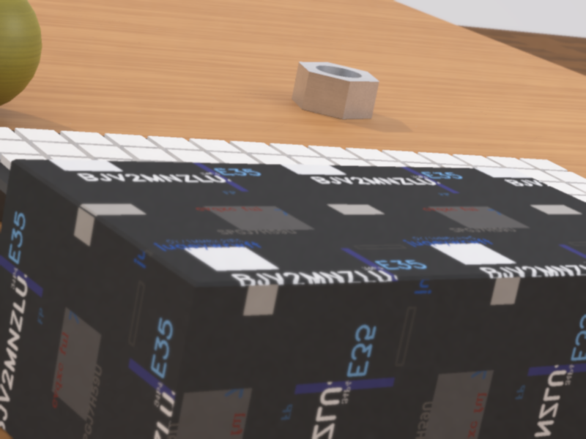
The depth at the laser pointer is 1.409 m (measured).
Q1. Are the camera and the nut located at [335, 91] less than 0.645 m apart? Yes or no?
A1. no

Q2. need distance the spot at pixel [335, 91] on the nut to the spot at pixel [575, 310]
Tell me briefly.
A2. Approximately 0.46 m.

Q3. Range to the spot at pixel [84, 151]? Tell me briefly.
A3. Estimated at 0.657 m.

